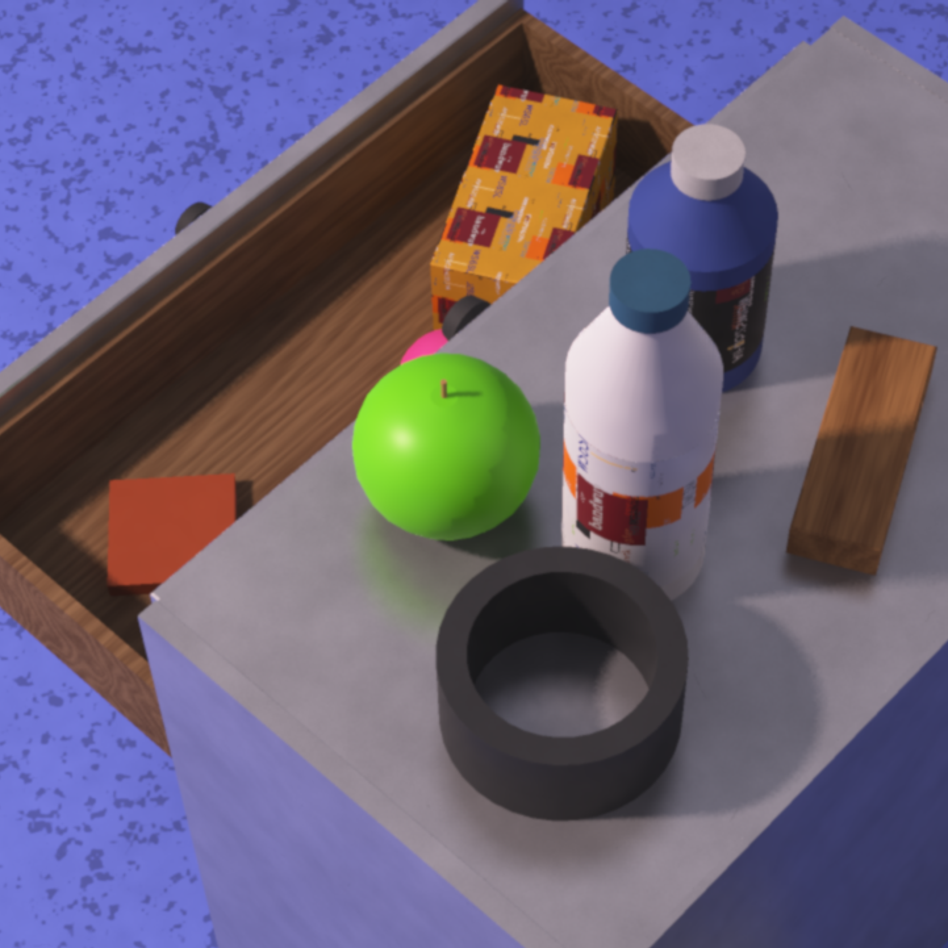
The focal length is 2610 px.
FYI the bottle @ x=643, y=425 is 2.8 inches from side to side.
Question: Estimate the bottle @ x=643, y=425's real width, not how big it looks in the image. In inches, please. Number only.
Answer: 2.8

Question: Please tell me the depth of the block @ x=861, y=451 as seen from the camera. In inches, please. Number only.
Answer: 53

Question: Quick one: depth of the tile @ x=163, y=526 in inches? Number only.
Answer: 63

